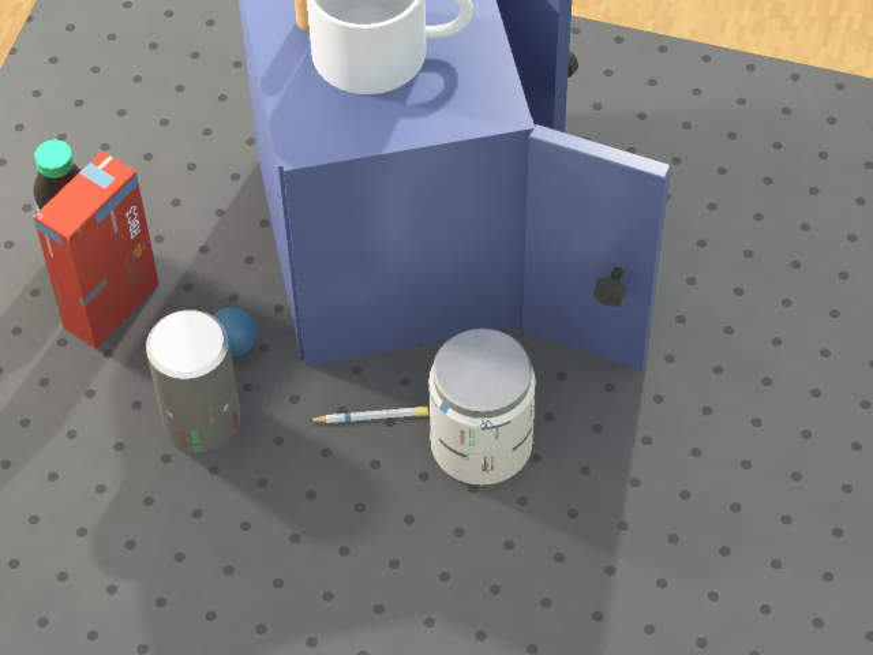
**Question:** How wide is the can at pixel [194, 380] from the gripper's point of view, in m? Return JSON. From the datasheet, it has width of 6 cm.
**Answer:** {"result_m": 0.06}

